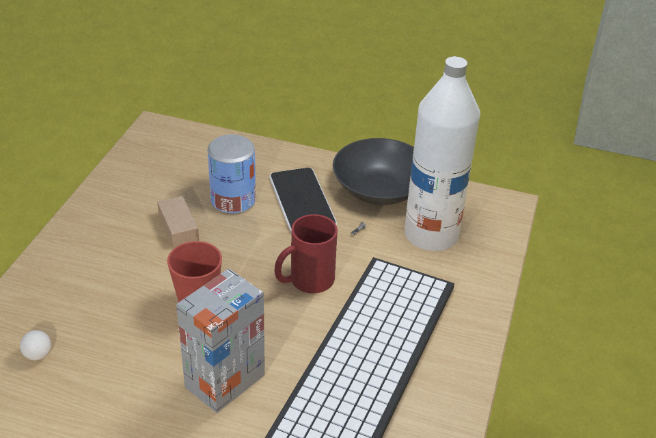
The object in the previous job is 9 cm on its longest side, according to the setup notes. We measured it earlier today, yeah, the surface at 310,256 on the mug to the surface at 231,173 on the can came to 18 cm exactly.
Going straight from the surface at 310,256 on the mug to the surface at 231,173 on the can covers 18 cm.
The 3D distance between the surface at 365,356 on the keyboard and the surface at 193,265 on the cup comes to 23.7 cm.
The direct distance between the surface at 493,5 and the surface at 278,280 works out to 251.7 cm.
